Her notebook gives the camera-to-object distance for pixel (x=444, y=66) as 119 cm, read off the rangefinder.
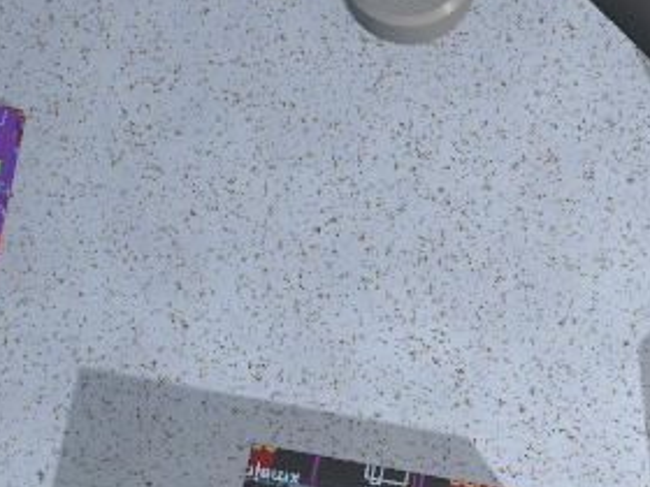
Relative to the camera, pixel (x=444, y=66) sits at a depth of 119 cm.
